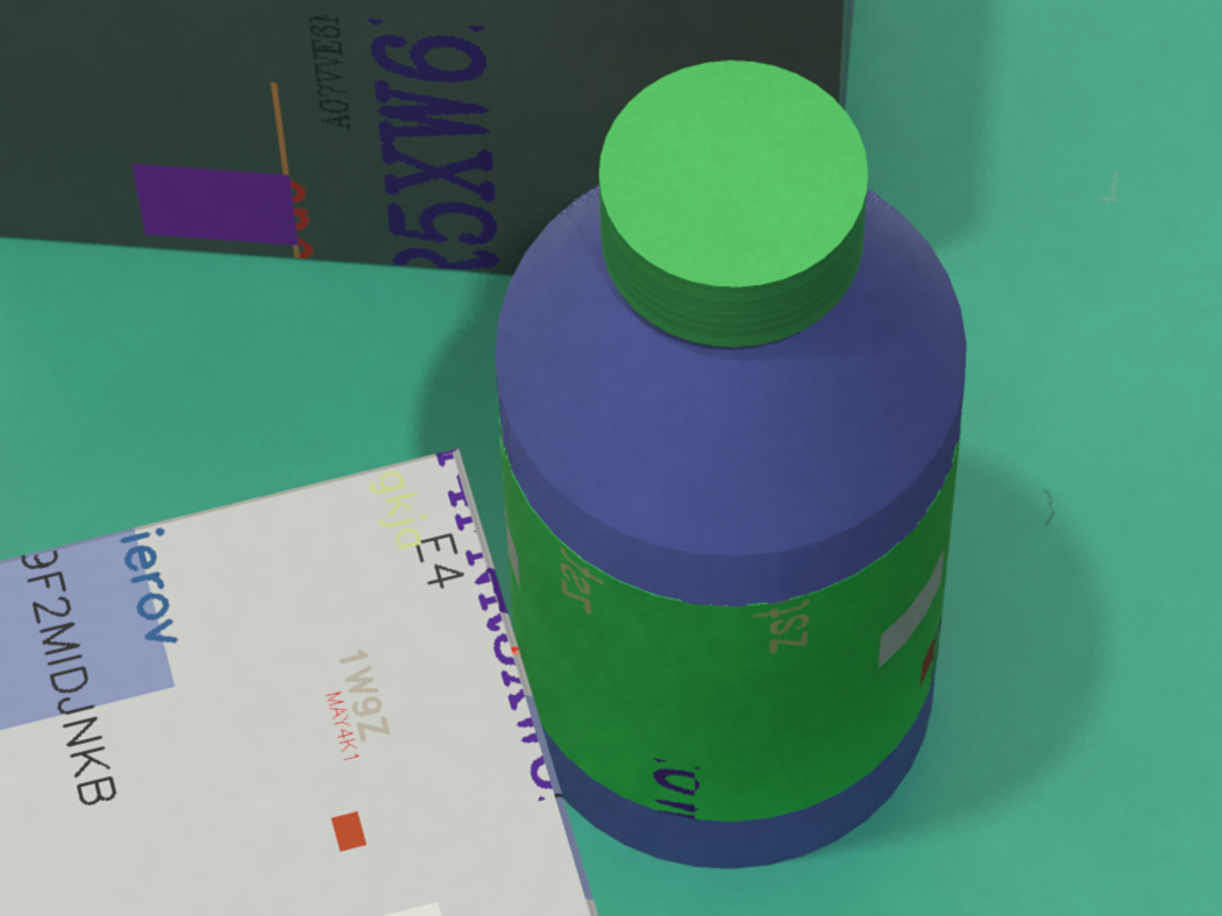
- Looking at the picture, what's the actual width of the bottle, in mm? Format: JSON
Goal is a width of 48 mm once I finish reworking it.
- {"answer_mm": 55}
